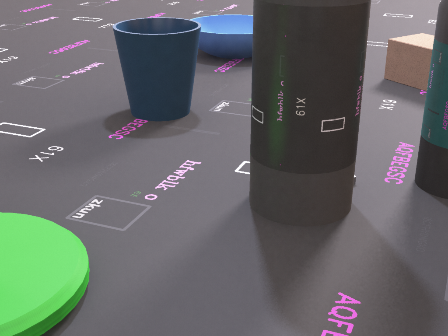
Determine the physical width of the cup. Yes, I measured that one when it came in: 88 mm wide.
88 mm
